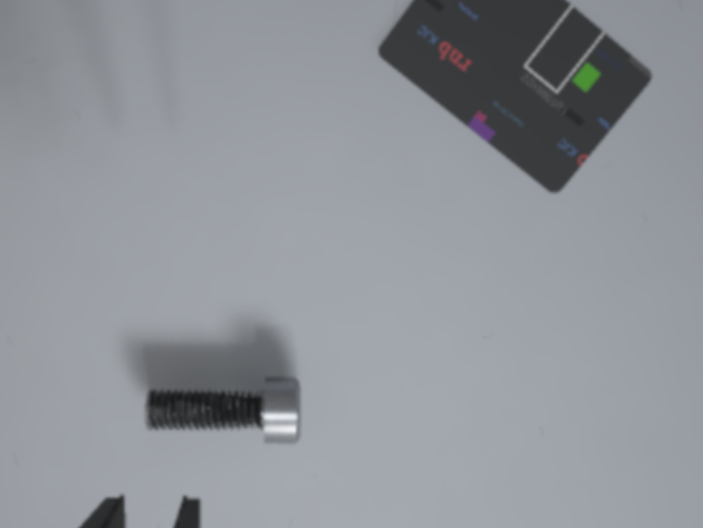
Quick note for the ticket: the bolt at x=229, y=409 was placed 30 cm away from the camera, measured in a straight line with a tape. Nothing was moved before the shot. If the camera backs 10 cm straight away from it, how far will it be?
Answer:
40 cm
